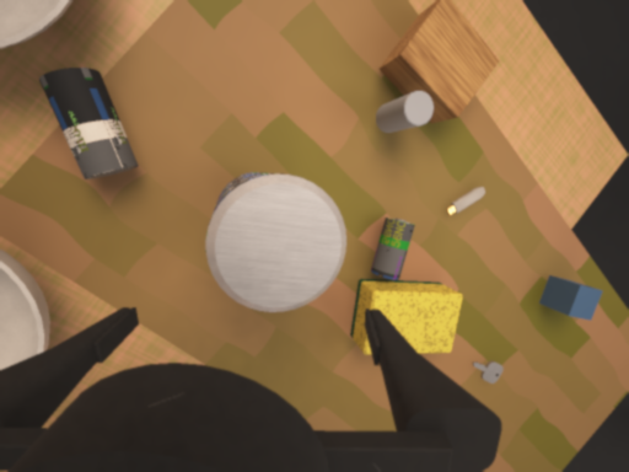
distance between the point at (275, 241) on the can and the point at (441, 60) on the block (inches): 8
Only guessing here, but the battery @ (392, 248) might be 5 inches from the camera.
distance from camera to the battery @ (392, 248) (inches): 11
